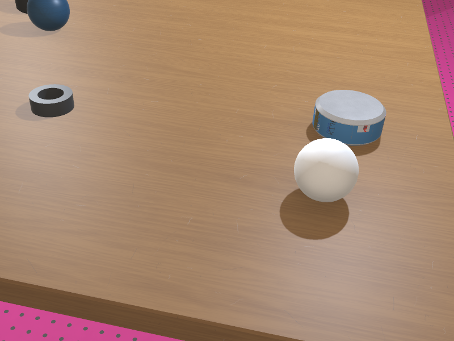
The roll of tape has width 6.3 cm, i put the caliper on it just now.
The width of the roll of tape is 6.3 cm.
